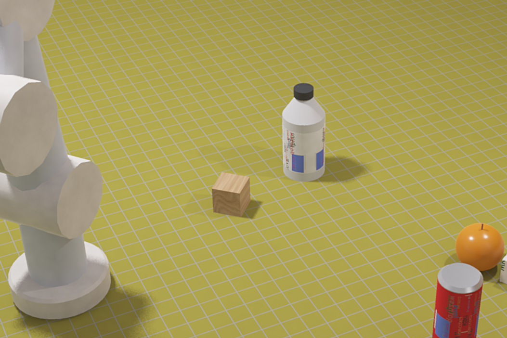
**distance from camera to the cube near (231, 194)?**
5 feet.

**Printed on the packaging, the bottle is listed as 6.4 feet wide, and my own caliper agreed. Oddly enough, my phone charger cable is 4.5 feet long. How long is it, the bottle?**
0.5 feet.

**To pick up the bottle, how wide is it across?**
It looks closer to 0.2 feet, so I'd double-check that 6.4 feet.

